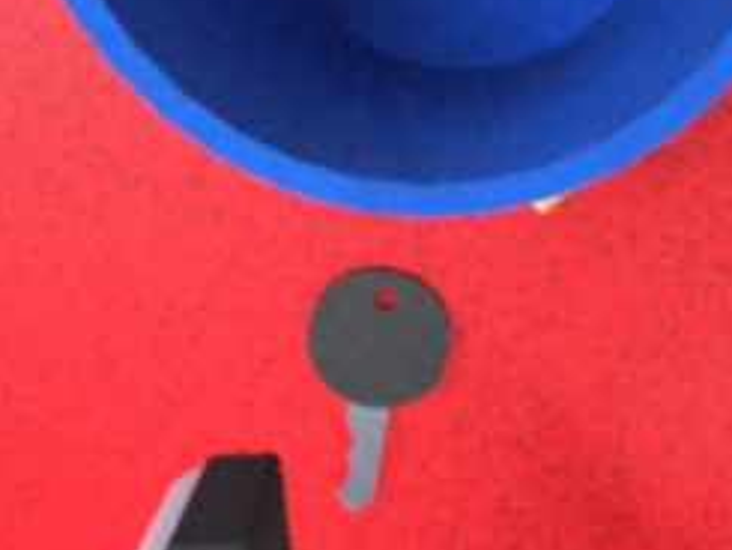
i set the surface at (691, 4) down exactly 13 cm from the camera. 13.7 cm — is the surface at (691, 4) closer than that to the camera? yes
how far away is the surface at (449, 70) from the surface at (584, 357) ~5.2 cm
